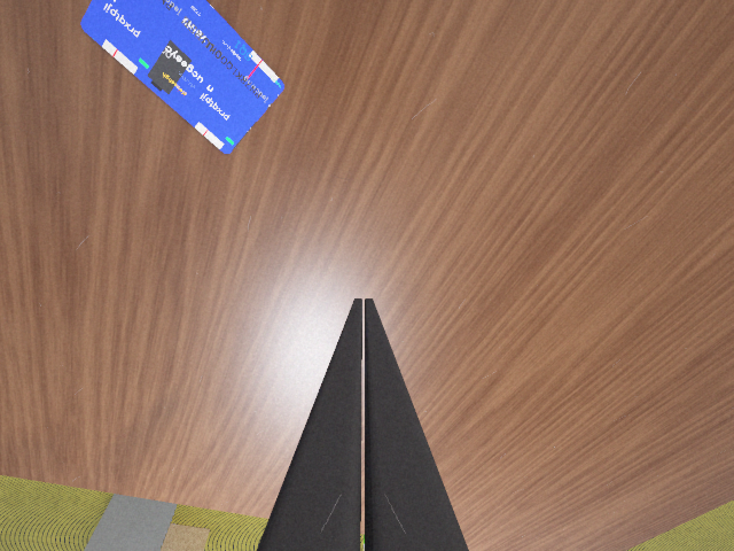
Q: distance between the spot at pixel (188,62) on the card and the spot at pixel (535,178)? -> Around 20.9 cm.
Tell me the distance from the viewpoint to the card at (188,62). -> Around 18.1 cm.
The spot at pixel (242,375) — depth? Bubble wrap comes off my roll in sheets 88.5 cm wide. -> Around 31.6 cm.
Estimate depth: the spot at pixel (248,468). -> Around 40.4 cm.
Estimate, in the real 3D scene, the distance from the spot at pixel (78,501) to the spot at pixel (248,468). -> Around 245.1 cm.
